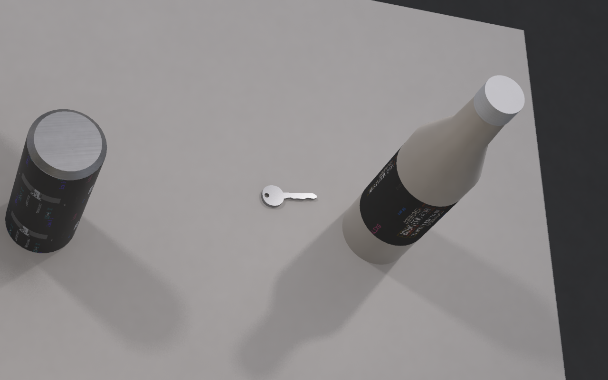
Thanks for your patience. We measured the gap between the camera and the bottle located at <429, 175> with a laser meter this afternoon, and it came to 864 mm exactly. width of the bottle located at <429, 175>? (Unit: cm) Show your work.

Depth ≈ 86.4 cm (given)
Edge pixels: (405, 142), (465, 194)
Span in the image = √((465 - 405)² + (194 - 142)²) = 79 px
Focal length ≈ 1170 px
True span = depth × span in the image / focal length = 86.4 × 79 / 1170 = 5.8 cm
